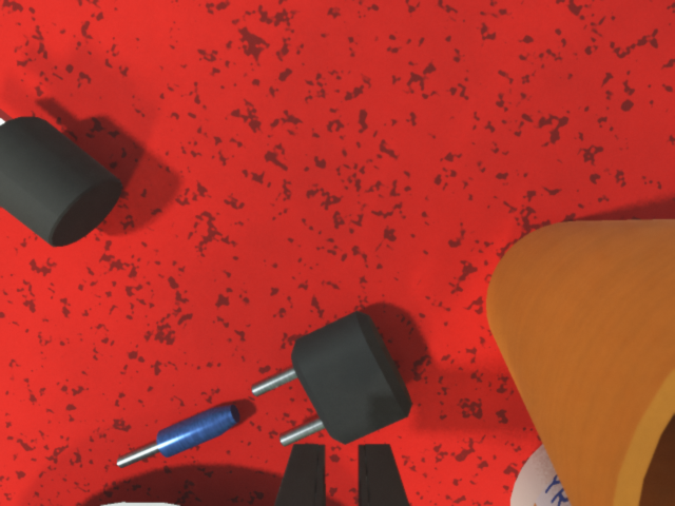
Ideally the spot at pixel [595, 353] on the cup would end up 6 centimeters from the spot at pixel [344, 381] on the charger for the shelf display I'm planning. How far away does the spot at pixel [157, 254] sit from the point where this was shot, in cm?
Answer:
Somewhere near 15.9 centimetres.
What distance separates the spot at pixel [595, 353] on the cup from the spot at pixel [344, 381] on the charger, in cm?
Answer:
I'd say 8.2 centimetres.
